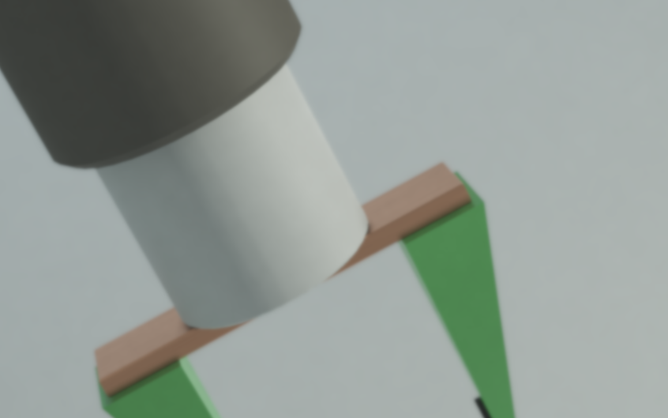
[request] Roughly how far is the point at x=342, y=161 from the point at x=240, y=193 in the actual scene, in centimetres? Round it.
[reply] 61 centimetres.
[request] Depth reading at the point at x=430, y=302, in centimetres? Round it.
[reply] 53 centimetres.
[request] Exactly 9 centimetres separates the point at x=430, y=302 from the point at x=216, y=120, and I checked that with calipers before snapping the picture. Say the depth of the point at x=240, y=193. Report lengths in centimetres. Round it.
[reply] 46 centimetres.
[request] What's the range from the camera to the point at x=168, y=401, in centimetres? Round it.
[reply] 49 centimetres.
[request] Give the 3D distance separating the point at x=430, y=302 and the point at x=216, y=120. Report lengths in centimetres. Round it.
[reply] 9 centimetres.
